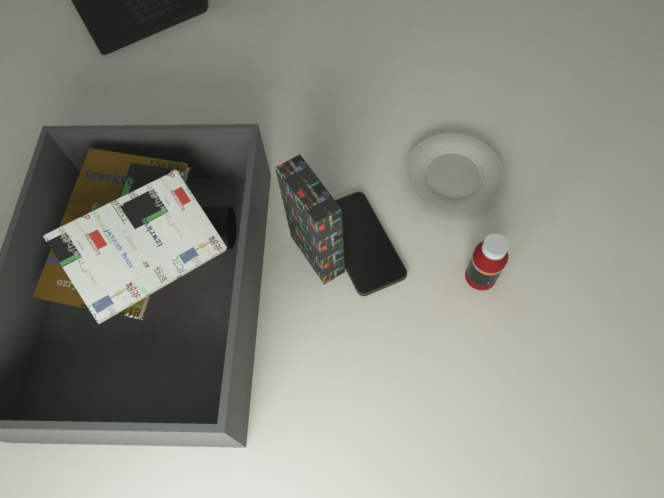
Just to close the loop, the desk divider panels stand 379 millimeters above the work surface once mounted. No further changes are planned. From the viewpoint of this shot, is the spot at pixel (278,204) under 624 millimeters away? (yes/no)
no

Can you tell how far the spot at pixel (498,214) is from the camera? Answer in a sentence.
The depth is 787 millimeters.

